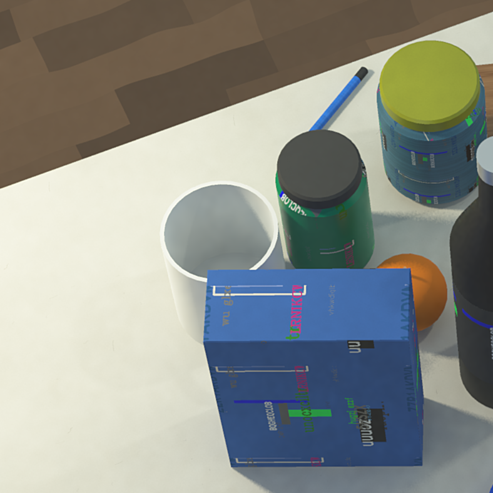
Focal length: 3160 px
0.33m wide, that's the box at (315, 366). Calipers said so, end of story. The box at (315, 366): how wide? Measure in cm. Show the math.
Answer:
Actual size ≈ 33.0 cm (as stated)
There's nothing to calculate: the width is 33.0 cm.
